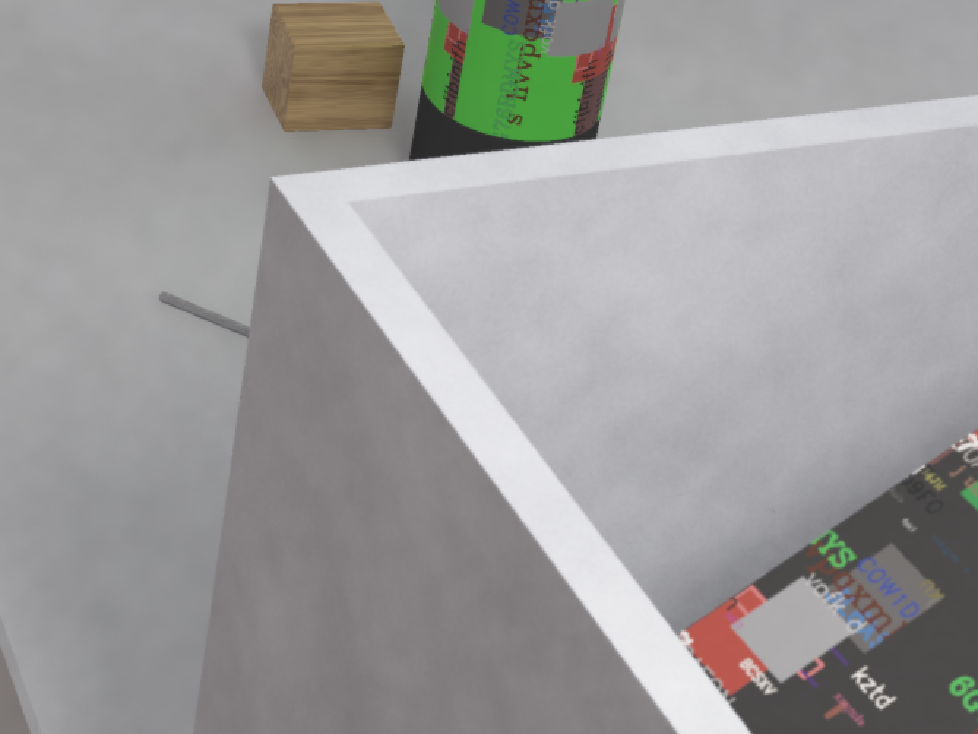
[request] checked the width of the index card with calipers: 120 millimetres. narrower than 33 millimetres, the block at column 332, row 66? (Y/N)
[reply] N.
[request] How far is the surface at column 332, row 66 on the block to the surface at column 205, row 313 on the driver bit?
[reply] 128 millimetres.
